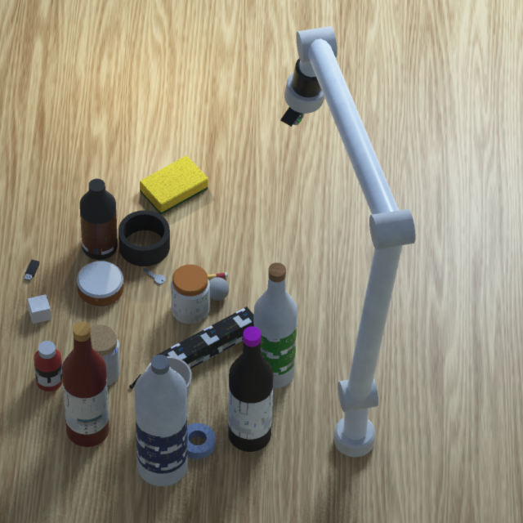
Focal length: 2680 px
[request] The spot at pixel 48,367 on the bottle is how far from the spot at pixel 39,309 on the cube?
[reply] about 16 cm
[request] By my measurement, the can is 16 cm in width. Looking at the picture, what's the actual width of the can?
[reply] 16 cm
